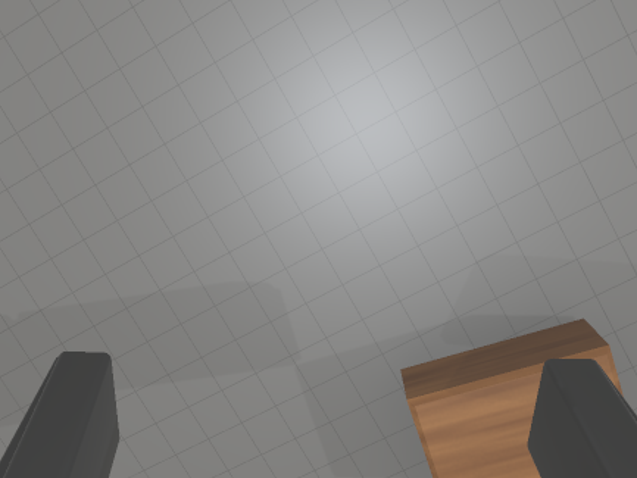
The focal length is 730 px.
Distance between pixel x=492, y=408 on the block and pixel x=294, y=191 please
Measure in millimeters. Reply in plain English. Estimated: 68 mm.
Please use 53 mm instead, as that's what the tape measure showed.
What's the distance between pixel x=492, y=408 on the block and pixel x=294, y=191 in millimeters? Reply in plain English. 53 mm
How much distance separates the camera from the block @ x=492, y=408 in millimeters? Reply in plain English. It's 133 mm away.
